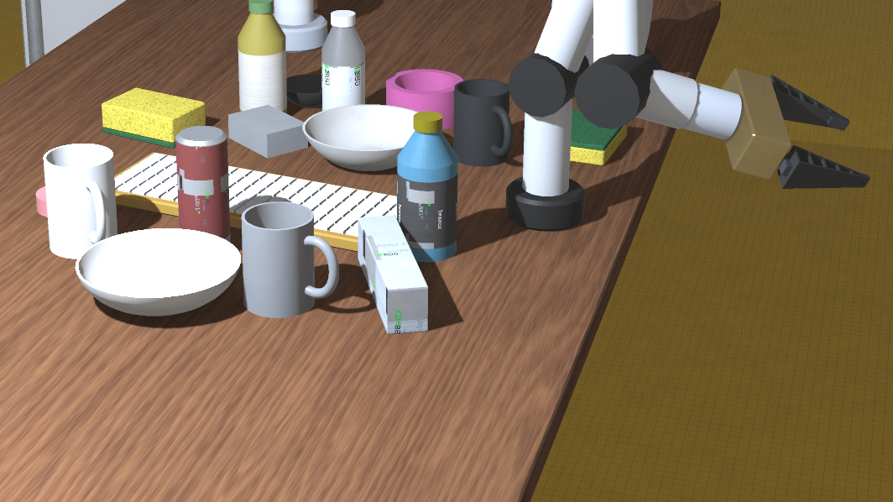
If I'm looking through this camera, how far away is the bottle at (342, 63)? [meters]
Roughly 2.18 metres.
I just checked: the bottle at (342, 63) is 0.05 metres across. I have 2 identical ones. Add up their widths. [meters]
That would be 0.1 metres.
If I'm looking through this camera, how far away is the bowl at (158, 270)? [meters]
Depth: 1.75 metres.
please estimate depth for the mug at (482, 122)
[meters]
The depth is 2 metres.
